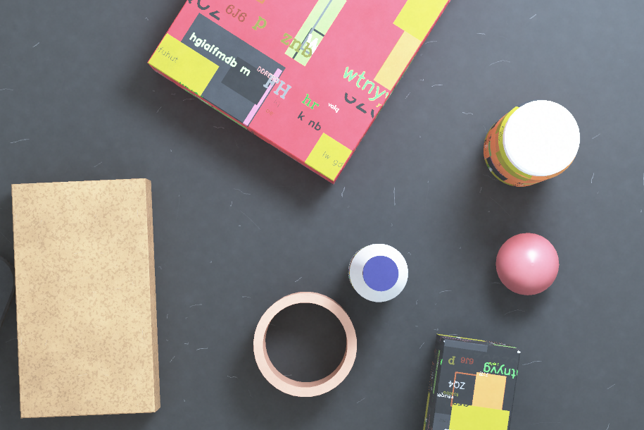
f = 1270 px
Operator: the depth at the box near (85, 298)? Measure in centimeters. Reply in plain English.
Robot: Close to 114.9 cm.
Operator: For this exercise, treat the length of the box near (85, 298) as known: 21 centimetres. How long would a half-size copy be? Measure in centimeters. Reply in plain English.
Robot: That comes to 10.5 cm.
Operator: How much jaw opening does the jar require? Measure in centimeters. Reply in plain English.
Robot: 6.6 cm
